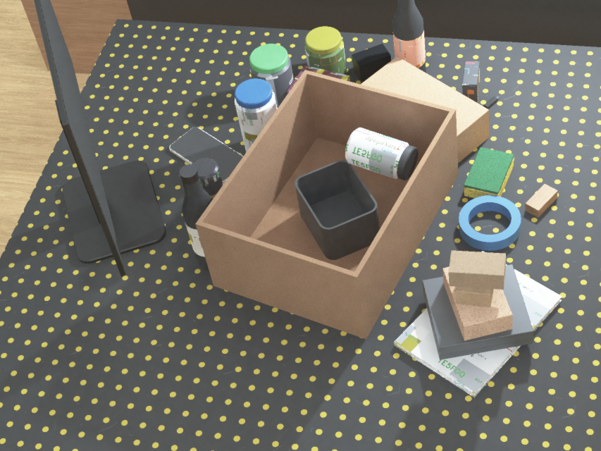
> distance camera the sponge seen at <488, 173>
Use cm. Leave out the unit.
217
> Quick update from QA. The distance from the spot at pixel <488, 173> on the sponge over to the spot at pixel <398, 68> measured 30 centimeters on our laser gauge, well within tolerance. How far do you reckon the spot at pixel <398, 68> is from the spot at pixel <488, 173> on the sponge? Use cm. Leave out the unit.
30
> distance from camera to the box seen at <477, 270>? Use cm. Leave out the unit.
188
